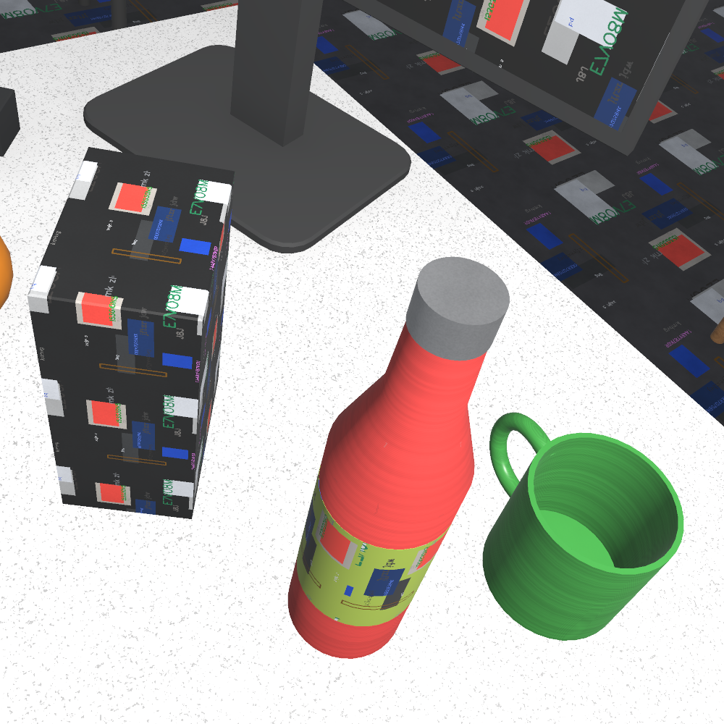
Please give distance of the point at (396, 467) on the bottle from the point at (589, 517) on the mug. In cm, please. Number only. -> 22
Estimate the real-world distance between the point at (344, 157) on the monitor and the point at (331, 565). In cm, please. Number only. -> 39.5
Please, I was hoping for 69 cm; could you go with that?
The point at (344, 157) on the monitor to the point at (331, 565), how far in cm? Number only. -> 39.5
